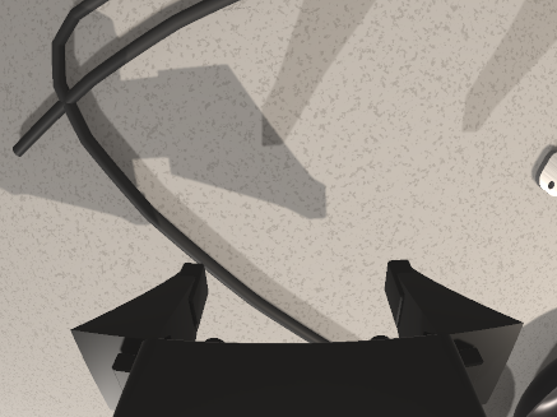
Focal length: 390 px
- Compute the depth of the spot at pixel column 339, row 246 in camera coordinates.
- around 6.3 in
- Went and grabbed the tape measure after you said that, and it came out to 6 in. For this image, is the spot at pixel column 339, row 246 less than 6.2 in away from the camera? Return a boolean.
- true
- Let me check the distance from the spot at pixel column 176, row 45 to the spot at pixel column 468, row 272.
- around 6 in
